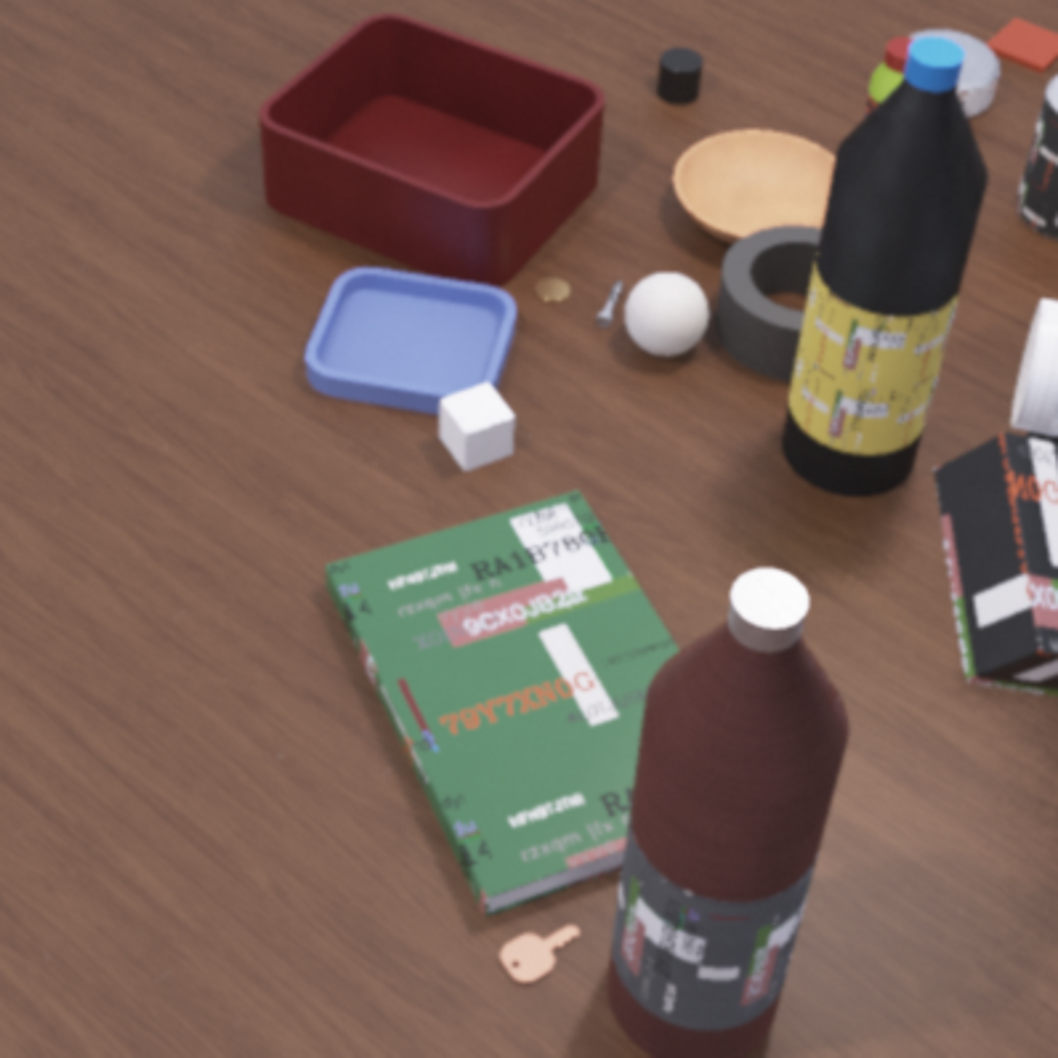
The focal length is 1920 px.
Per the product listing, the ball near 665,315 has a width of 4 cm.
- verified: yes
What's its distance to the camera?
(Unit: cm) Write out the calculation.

Real span = 4.0 cm, as given
Endpoints: (626, 315), (705, 315)
Span in pixels = 705 - 626 = 79 px
Distance = focal length * real span / span in pixels = 1920 * 4.0 / 79 = 97.2 cm
